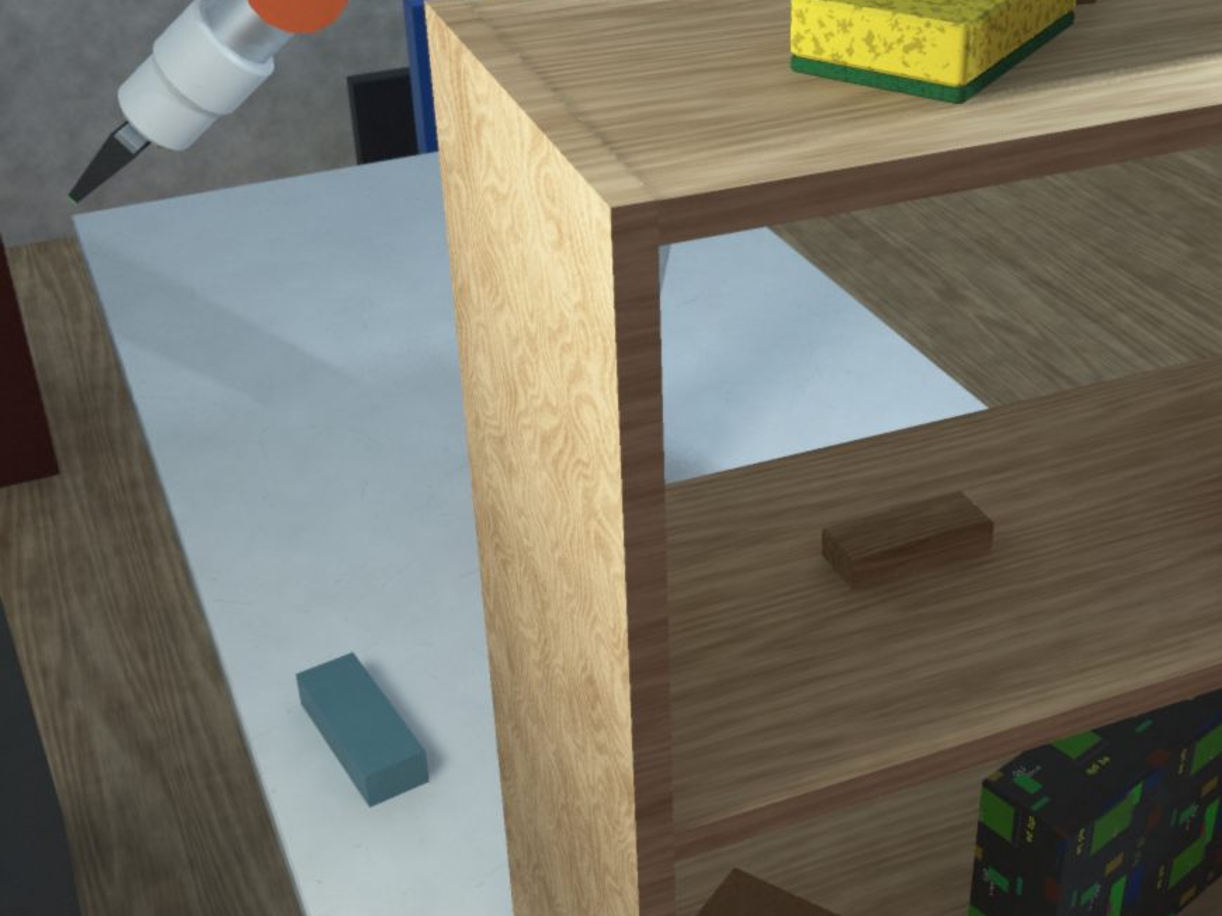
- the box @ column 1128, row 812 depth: 0.87 m.
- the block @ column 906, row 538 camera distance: 0.81 m.
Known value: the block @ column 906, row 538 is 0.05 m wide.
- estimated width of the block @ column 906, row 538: 0.05 m.
